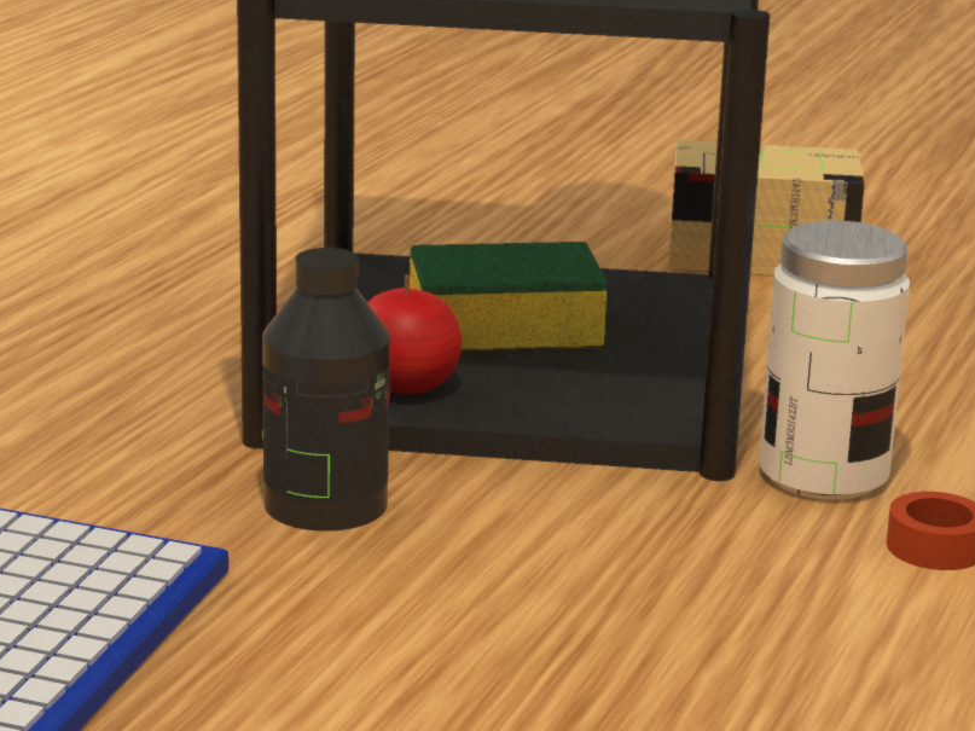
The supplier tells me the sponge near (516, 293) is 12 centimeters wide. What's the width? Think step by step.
Actual span = 12.0 cm (given)
So the width is 12.0 cm.
